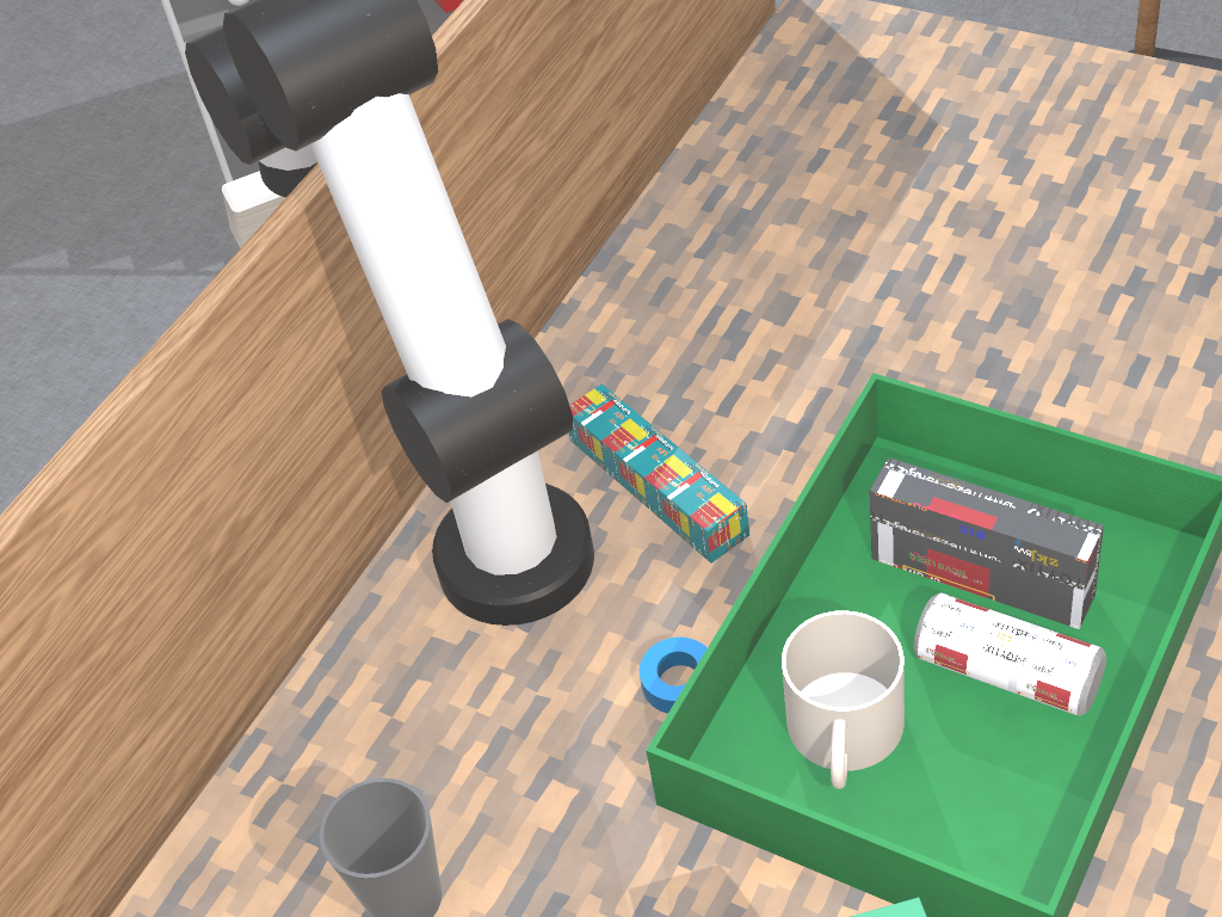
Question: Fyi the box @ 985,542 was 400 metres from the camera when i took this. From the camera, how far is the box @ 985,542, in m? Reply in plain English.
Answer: About 1.4 metres, going by the photo. Is 400 metres a typo?

